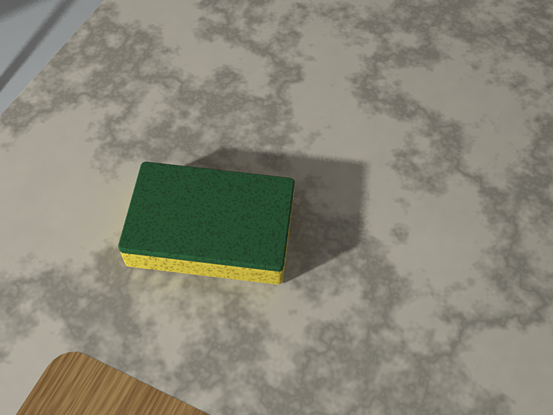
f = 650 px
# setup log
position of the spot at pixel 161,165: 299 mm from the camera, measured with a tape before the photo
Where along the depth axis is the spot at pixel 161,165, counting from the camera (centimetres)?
29.9 centimeters
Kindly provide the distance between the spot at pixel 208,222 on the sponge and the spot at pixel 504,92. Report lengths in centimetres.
18 centimeters
